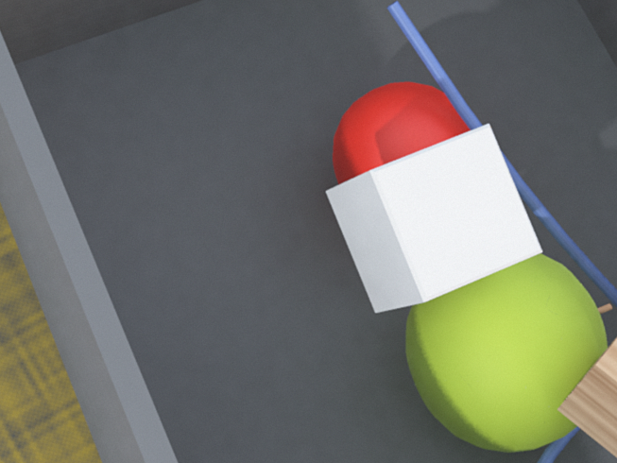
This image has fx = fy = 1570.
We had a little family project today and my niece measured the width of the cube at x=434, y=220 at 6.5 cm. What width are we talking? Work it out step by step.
Actual size = 6.5 cm, as given
So the width is 6.5 cm.
